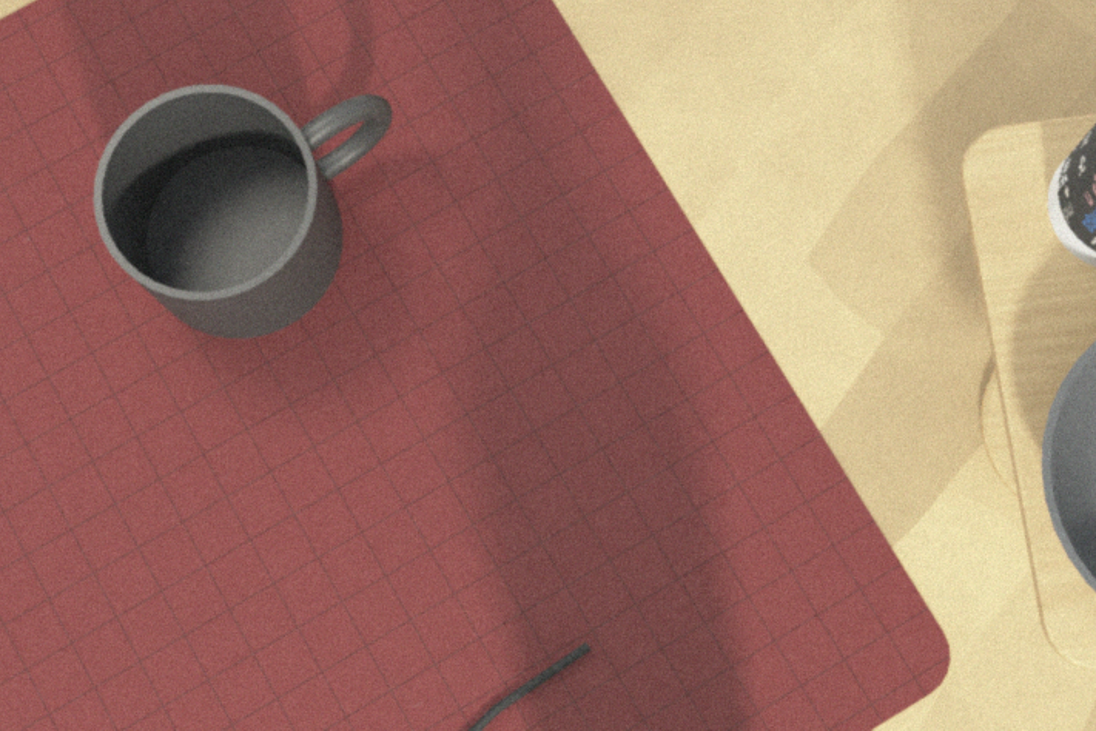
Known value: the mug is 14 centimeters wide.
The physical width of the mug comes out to 14 centimeters.
